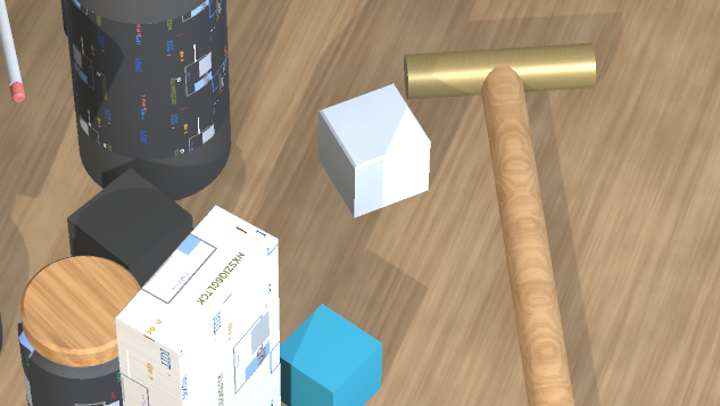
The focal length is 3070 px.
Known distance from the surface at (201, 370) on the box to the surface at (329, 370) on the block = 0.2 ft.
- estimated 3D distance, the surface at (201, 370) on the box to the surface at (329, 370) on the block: 0.2 ft
